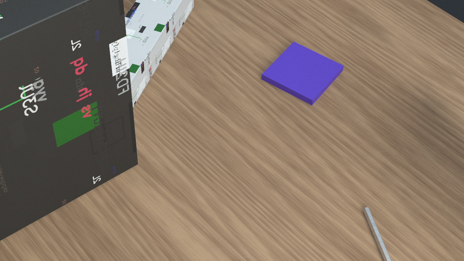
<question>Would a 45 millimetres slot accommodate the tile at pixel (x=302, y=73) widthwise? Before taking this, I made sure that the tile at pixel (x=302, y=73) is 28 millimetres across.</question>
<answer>yes</answer>
